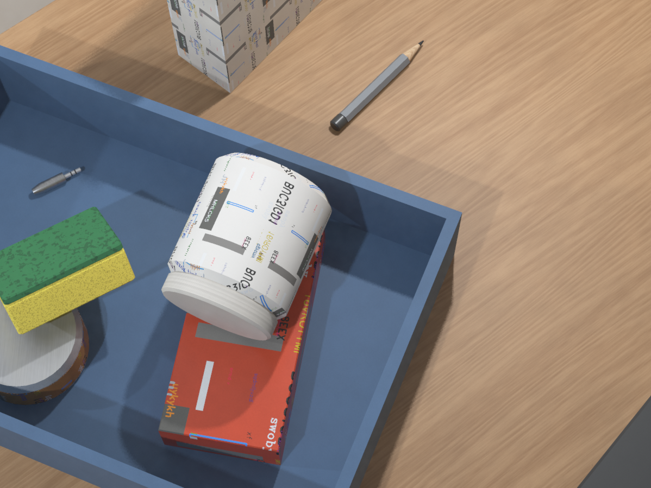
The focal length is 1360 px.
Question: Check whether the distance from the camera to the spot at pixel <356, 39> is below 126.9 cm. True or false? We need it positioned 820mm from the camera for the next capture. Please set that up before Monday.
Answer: true

